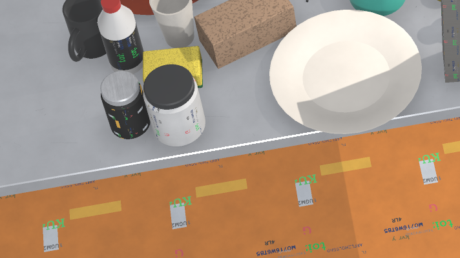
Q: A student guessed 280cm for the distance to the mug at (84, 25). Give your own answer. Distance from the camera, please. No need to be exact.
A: ~269cm
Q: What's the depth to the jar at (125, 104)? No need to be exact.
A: ~258cm
